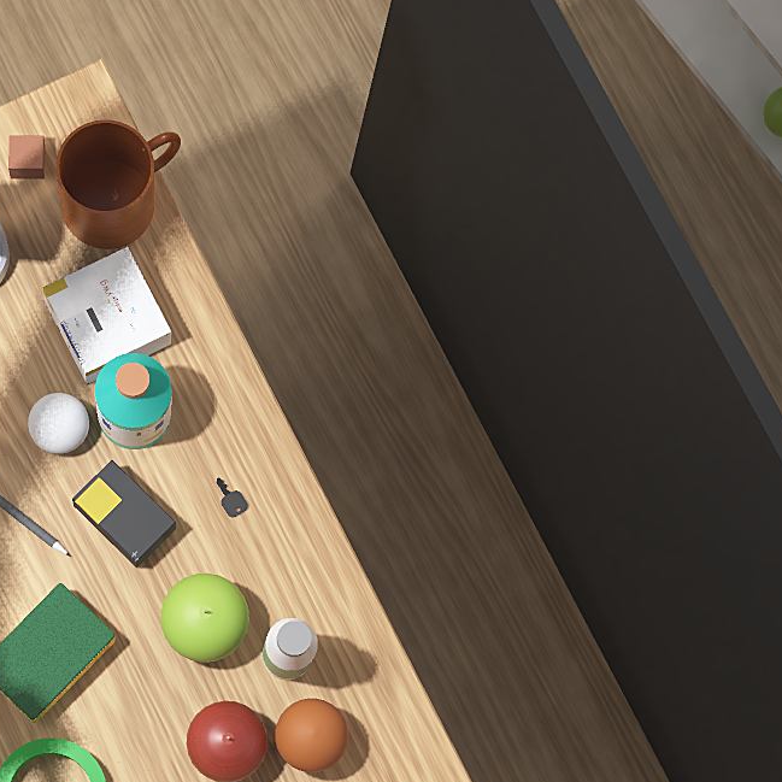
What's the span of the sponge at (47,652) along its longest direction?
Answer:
About 0.11 meters.
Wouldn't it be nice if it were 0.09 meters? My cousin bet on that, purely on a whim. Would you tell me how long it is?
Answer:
About 0.11 meters.
